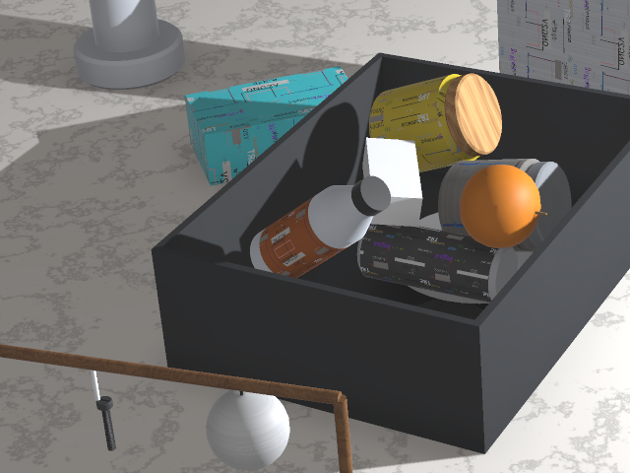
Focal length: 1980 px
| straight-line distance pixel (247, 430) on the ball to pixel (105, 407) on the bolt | 0.4 ft |
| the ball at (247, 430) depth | 4.3 ft |
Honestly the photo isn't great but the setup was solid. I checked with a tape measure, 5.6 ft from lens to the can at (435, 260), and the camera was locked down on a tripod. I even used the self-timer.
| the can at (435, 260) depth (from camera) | 5.6 ft |
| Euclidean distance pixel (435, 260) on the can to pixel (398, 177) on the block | 0.3 ft |
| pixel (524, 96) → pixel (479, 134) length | 0.3 ft |
